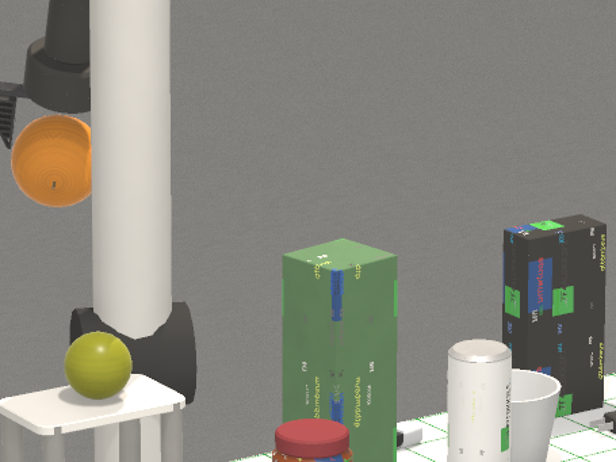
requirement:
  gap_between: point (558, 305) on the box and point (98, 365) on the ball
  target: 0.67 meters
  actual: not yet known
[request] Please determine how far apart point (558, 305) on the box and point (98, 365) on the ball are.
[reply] 0.65 meters
